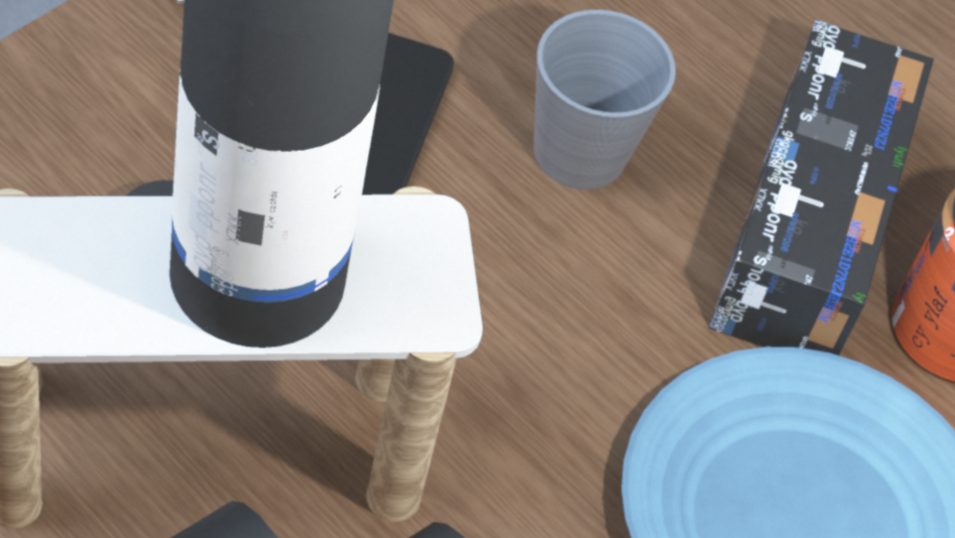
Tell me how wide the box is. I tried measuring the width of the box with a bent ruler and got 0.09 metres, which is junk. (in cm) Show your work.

Depth ≈ 128.9 cm
Endpoints: (759, 173), (888, 216)
Span in pixels = √((888 − 759)² + (216 − 173)²) = 136 px
Focal length ≈ 2250 px
Physical span = depth × span in pixels ÷ focal length = 128.9 × 136 ÷ 2250 = 7.8 cm
